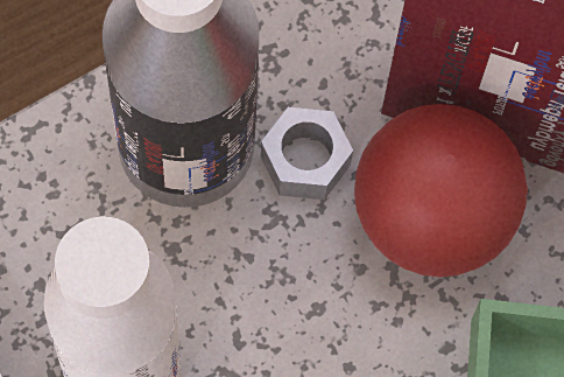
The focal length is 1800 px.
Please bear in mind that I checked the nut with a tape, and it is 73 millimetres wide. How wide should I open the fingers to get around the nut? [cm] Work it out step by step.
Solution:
Actual size = 7.3 cm (as stated)
So the width is 7.3 cm.
